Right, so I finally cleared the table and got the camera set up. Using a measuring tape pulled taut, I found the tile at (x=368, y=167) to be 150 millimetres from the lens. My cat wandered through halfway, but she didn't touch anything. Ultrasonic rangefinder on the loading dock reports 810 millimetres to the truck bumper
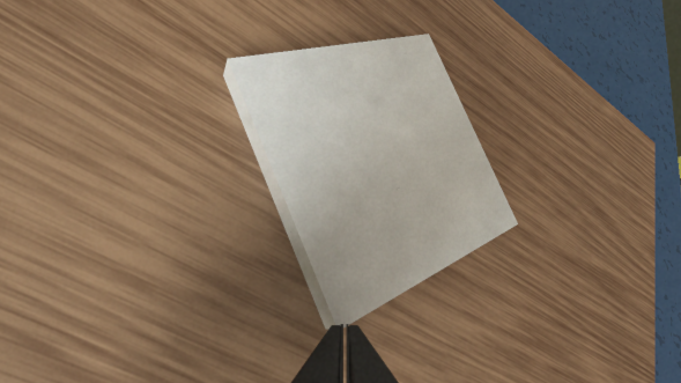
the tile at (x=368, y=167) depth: 150 millimetres
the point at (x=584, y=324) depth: 196 millimetres
